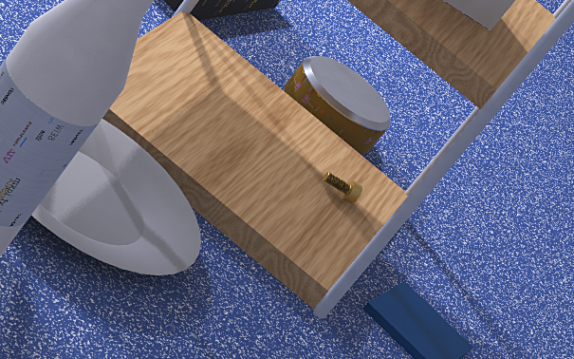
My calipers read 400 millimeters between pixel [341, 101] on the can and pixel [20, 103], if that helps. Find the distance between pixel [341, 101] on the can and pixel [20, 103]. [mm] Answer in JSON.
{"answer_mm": 400}
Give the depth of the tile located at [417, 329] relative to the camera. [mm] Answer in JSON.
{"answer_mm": 1041}
